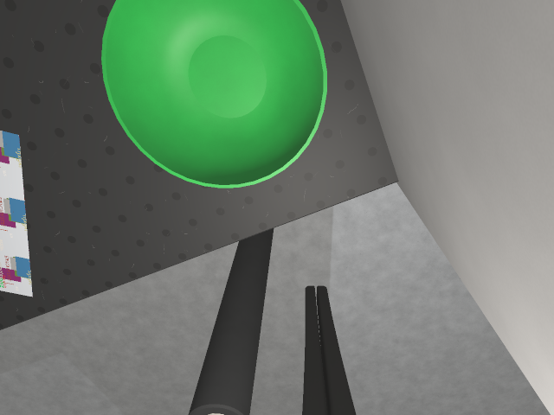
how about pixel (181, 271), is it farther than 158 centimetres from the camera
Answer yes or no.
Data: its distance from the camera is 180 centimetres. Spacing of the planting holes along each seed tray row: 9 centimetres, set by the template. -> Yes.
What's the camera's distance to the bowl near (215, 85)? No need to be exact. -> Along the camera's viewing axis, the bowl near (215, 85) is 40 centimetres out.
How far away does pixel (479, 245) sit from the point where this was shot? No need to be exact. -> Along the camera's viewing axis, pixel (479, 245) is 19 centimetres out.
